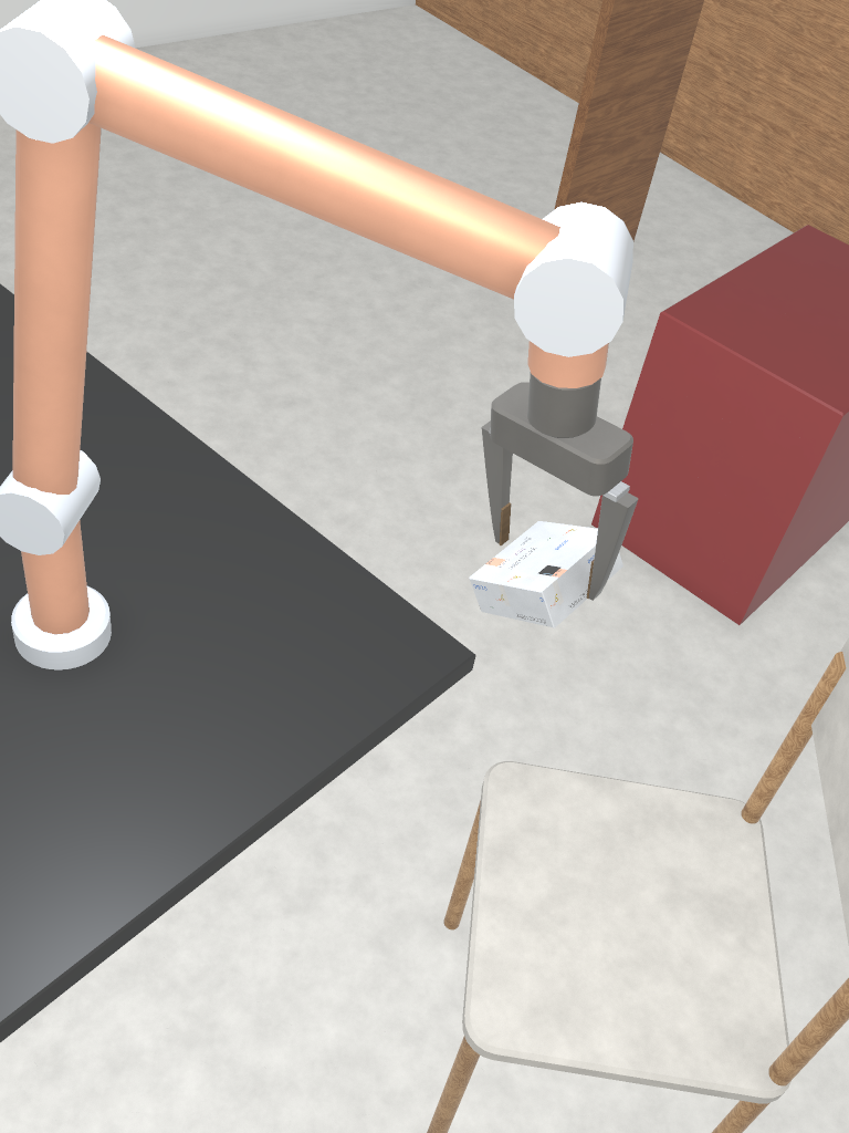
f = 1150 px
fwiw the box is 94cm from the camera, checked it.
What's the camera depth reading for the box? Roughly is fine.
94cm

